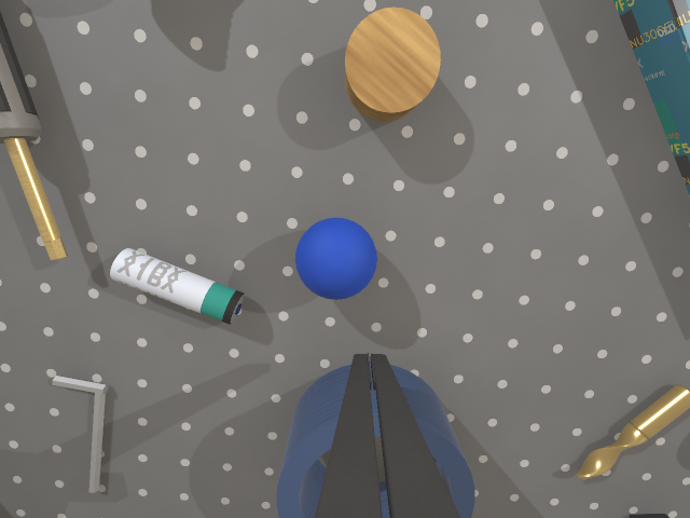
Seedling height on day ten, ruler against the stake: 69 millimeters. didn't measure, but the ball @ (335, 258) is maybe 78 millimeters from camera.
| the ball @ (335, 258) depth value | 153 millimeters |
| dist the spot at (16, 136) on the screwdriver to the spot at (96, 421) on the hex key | 163 millimeters |
